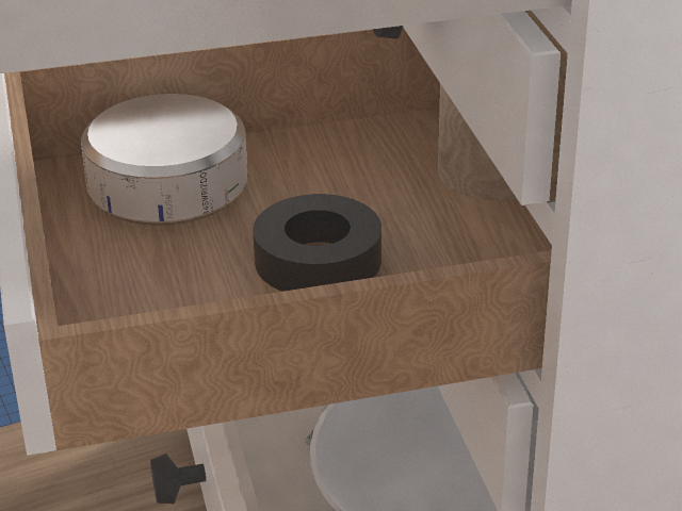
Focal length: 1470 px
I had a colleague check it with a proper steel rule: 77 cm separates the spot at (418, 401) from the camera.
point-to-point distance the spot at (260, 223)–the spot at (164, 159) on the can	5 cm
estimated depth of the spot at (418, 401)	77 cm
